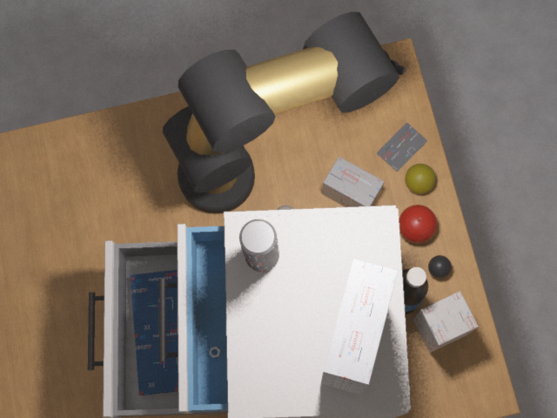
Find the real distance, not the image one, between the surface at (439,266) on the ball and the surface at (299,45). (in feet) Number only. 3
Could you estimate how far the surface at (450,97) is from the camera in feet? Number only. 8
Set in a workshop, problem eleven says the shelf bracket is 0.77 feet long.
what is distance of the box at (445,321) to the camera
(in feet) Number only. 5
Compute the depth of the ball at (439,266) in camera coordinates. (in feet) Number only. 6
